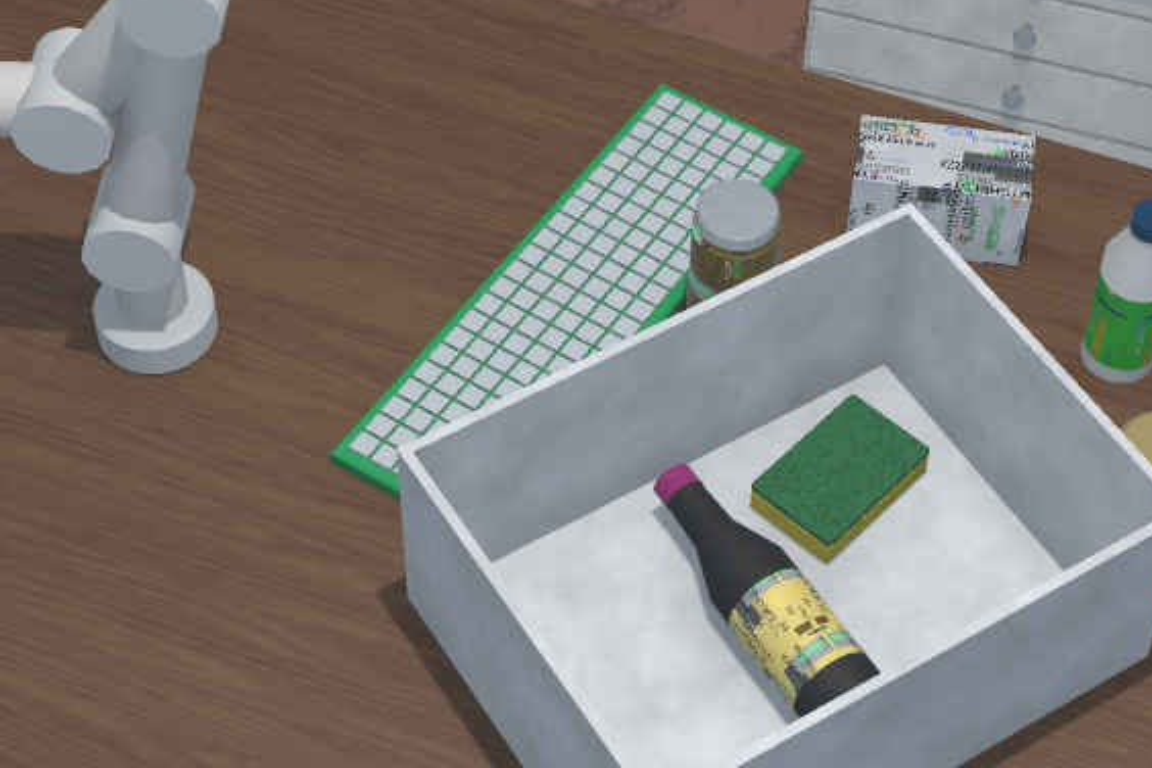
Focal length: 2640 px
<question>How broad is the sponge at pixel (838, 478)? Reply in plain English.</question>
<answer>Somewhere near 0.08 meters.</answer>
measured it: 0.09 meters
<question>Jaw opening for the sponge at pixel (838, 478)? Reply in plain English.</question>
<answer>The stated value is 0.09 meters.</answer>
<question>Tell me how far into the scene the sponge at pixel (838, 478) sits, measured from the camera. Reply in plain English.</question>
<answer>2.15 meters from the camera.</answer>
